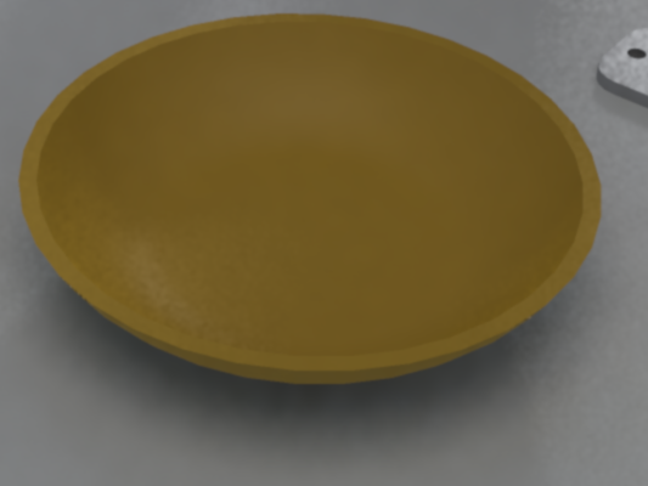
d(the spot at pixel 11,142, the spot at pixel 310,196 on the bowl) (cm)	6
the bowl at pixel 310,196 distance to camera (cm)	29
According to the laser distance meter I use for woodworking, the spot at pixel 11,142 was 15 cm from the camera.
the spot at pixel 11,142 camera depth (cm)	15
